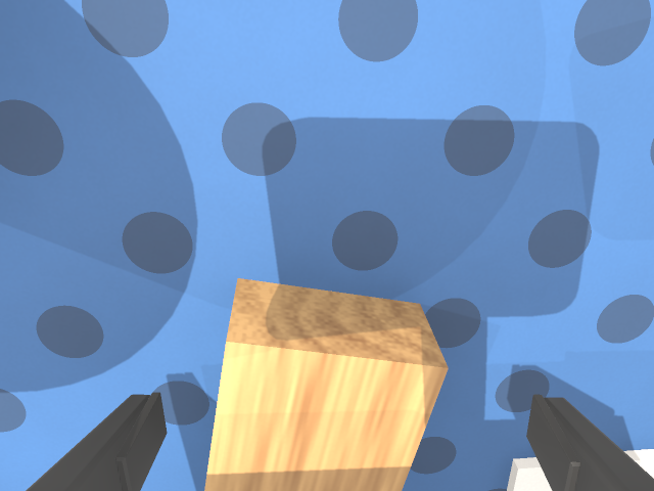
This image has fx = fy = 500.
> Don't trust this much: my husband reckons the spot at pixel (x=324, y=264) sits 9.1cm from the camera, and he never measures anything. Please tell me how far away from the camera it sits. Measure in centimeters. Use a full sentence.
The camera sees the spot at pixel (x=324, y=264) at a depth of 10.6cm.
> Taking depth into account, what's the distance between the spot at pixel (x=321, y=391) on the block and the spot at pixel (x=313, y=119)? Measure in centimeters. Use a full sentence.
The segment joining the spot at pixel (x=321, y=391) on the block and the spot at pixel (x=313, y=119) has a length of 5cm.
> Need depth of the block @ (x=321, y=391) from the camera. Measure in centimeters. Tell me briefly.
In camera coordinates, the block @ (x=321, y=391) has a depth of 9.2cm.
